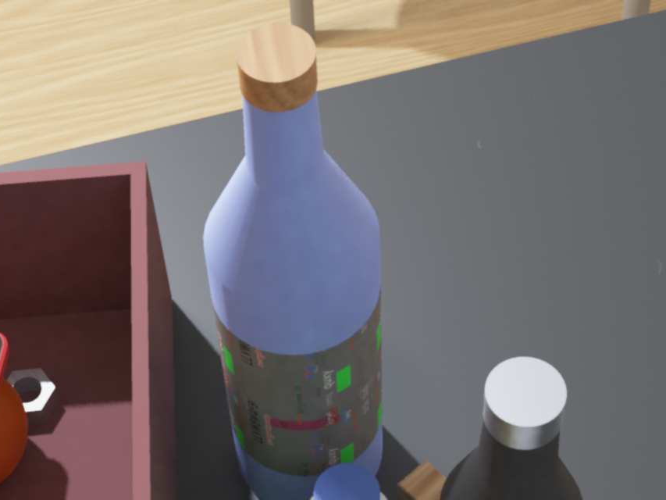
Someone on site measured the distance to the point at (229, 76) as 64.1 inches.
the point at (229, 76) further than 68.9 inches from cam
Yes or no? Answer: No.
